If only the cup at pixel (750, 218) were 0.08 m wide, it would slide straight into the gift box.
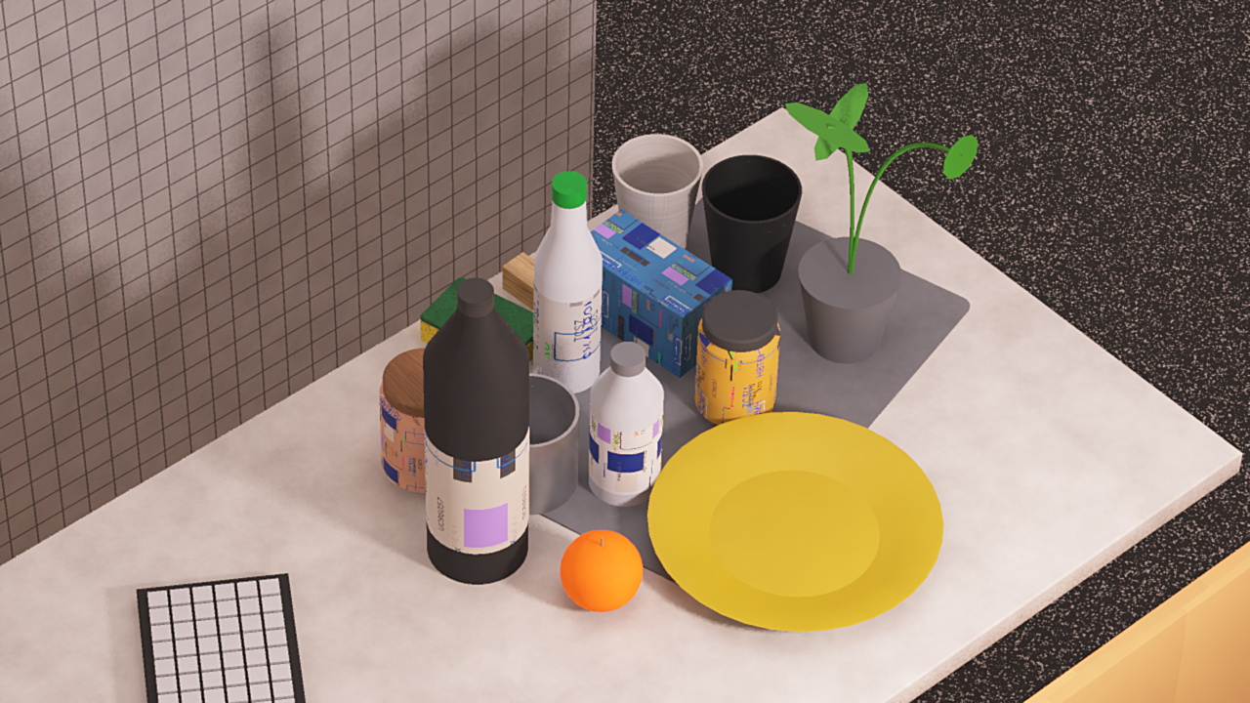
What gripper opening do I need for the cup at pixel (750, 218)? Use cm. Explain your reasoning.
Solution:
Depth: about 356.0 cm
Opposite edges: (705, 212), (791, 233)
Size in the image = sqrt((791 - 705)^2 + (233 - 212)^2) = 89 px
Focal length: about 3930 px
Actual size = depth * size in the image / focal length = 356.0 * 89 / 3930 = 8.1 cm
